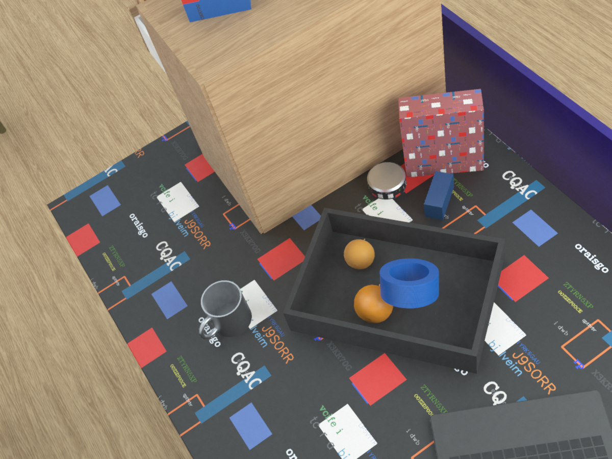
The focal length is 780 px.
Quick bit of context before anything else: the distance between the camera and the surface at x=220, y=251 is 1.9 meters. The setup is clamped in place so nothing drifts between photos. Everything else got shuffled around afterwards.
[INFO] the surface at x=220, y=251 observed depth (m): 1.9
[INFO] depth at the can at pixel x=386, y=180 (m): 1.88
